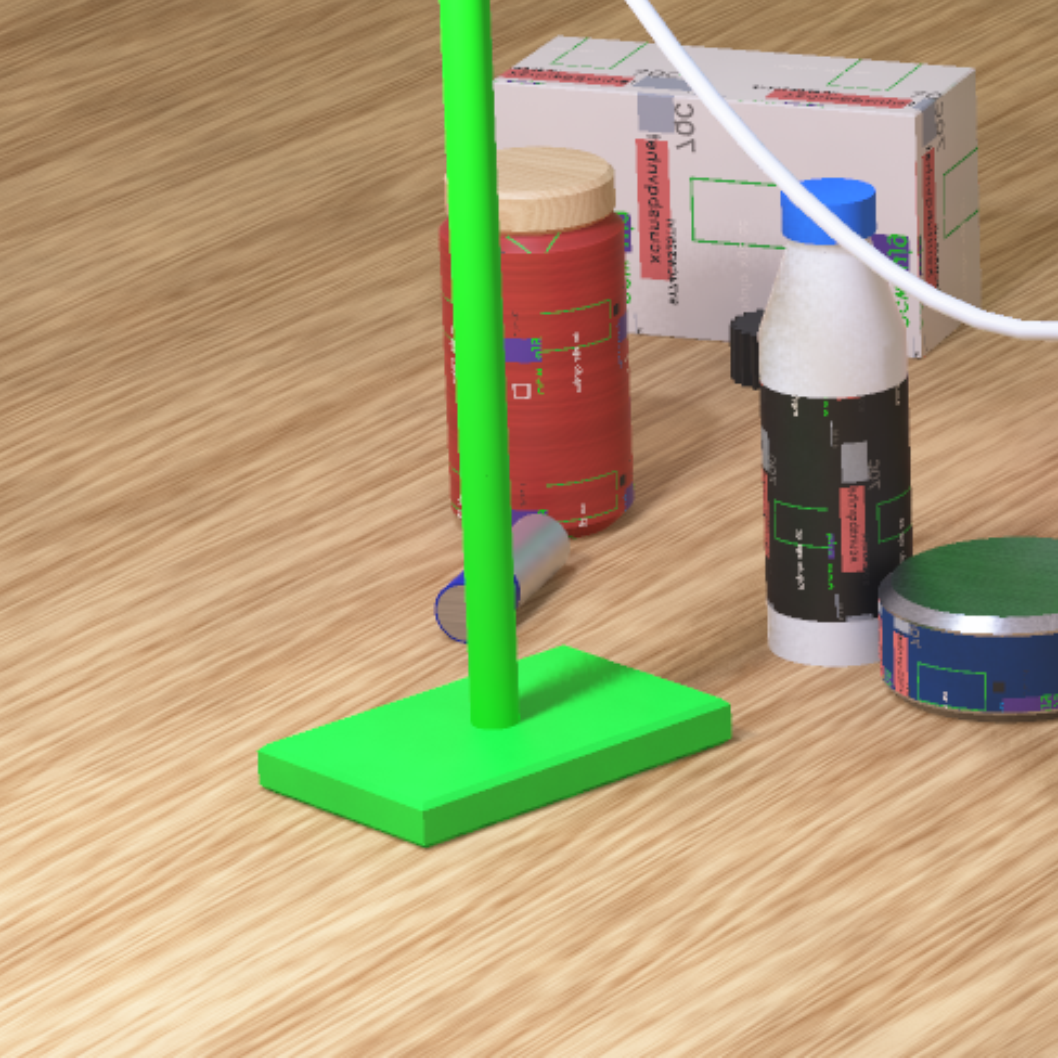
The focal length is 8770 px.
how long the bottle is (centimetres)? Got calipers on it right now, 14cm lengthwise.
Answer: 14cm
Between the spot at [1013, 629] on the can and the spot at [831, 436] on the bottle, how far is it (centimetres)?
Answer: 9cm
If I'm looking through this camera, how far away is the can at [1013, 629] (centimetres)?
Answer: 276cm
